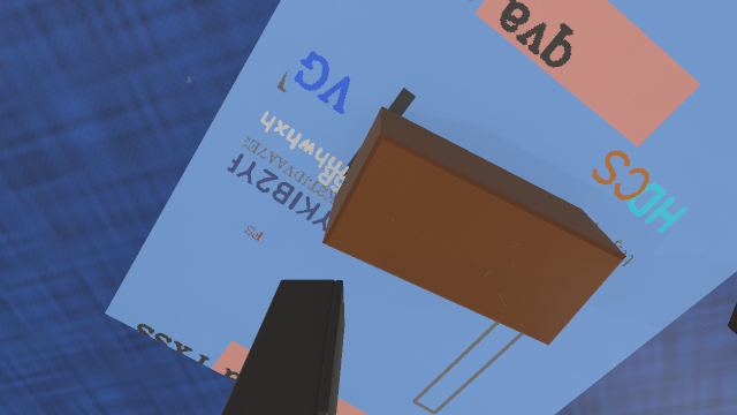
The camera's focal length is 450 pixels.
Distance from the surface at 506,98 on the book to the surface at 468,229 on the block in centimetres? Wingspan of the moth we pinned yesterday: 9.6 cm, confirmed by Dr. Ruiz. around 3.6 cm
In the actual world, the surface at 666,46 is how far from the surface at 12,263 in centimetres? around 20.3 cm
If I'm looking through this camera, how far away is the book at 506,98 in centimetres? around 10.8 cm
